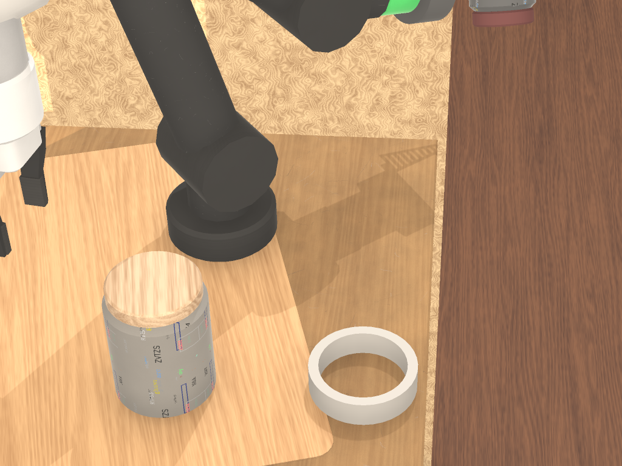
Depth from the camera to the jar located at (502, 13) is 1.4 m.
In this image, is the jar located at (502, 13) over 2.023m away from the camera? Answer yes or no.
No.

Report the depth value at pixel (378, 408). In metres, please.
Roughly 1.182m.

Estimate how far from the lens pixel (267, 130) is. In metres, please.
Roughly 1.676m.

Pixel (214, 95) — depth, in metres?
Roughly 1.255m.

